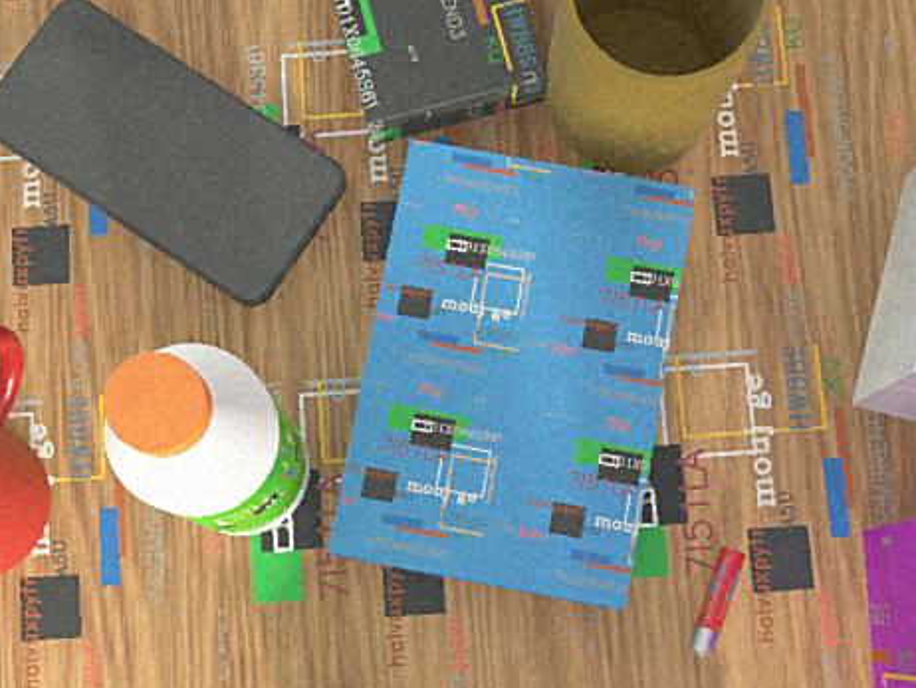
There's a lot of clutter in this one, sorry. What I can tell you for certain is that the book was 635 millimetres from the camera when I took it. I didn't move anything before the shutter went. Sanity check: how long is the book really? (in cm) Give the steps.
Depth = 63.5 cm, as given
Edges: (476, 582), (550, 163)
Size in the image = √((550 − 476)² + (582 − 163)²) = 425 px
Focal length ≈ 1290 px
Actual size = depth × size in the image ÷ focal length = 63.5 × 425 ÷ 1290 = 20.9 cm
